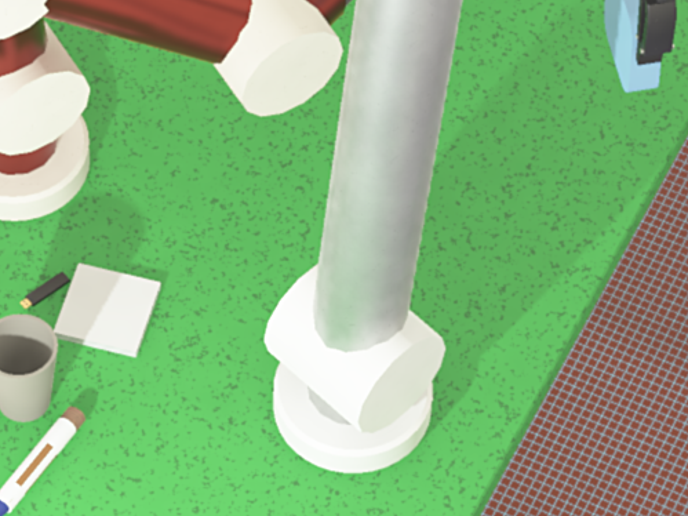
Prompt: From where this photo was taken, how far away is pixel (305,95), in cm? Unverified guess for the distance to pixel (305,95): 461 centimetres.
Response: 369

